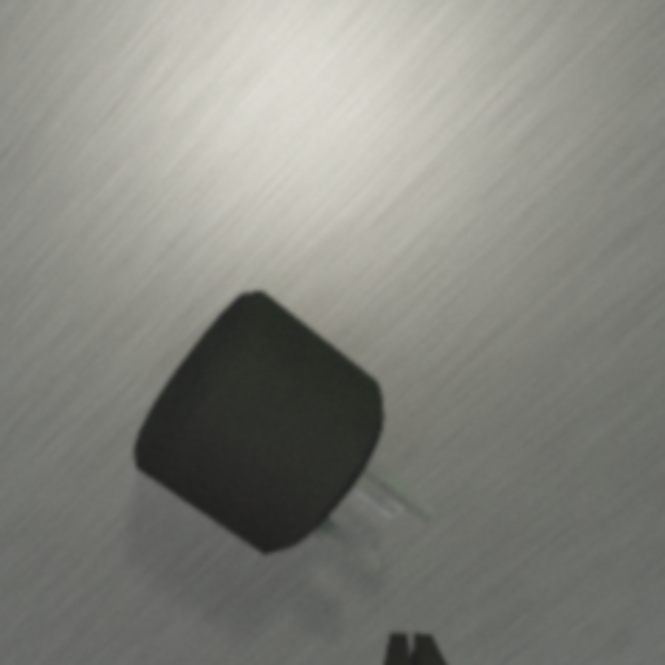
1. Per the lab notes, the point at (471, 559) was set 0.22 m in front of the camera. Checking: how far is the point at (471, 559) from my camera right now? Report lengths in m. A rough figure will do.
0.22 m, going by the figure you gave.
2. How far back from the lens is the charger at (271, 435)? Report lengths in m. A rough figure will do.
Depth: 0.16 m.
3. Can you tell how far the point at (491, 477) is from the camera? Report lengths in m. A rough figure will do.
The camera is 0.21 m from the point at (491, 477).
